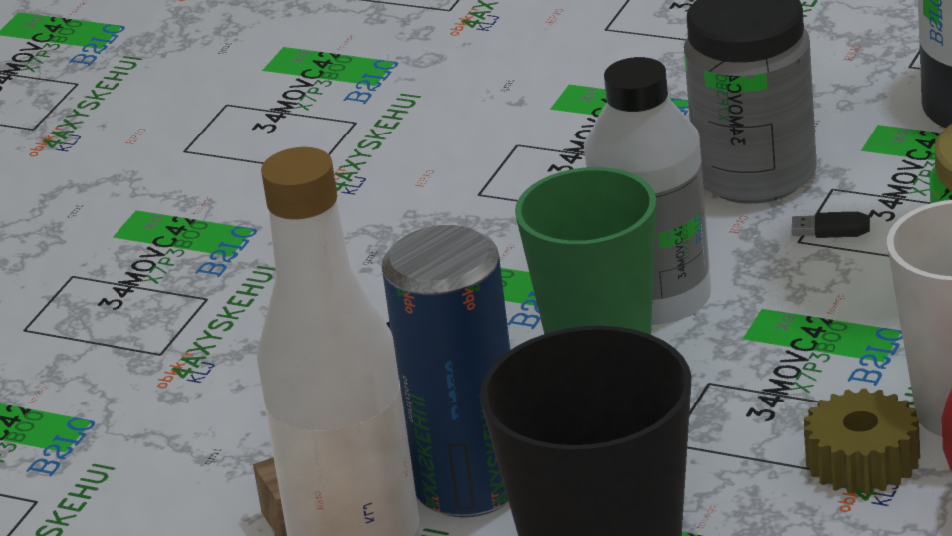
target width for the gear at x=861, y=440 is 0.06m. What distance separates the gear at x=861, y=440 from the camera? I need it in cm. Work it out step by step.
Real span ≈ 5.3 cm
Edges: (804, 440), (919, 440)
Apparent span = 919 - 804 = 115 px
Focal length ≈ 3460 px
Distance from the camera = focal length * real span / apparent span = 3460 * 5.3 / 115 = 159.5 cm
